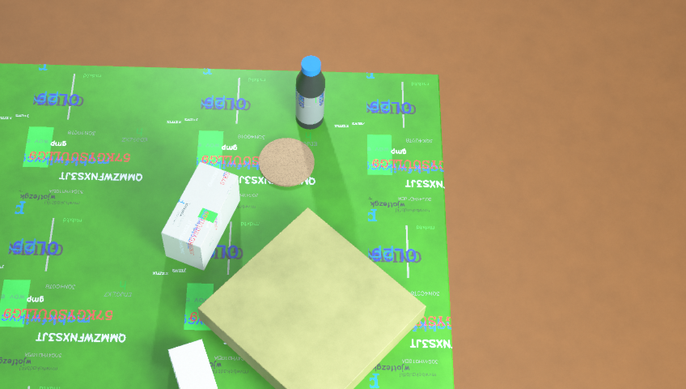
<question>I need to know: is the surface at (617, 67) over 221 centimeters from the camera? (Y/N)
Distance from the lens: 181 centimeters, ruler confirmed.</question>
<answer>N</answer>
